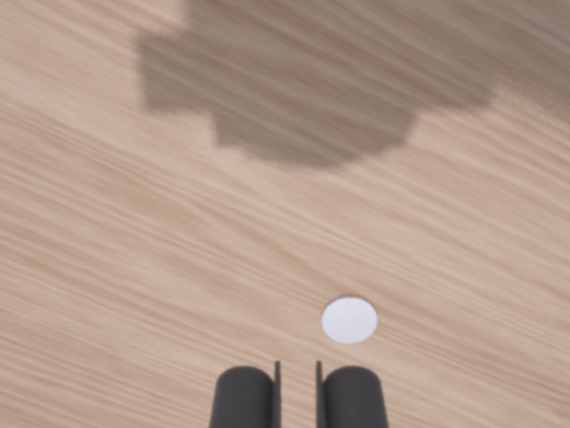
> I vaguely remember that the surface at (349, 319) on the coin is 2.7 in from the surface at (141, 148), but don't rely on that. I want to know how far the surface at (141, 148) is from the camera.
Its depth is about 7.9 in.
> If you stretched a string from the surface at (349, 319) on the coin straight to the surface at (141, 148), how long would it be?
About 3.8 in, straight-line.
